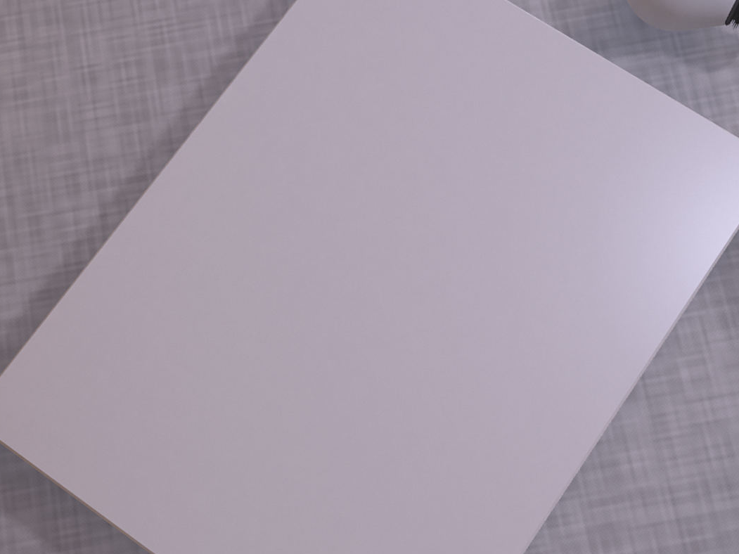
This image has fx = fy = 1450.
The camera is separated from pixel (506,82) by 50 centimeters.
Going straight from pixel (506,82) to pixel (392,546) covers 16 centimeters.
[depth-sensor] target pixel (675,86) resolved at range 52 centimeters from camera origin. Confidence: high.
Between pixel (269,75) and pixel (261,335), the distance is 9 centimeters.
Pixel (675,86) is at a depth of 52 centimeters.
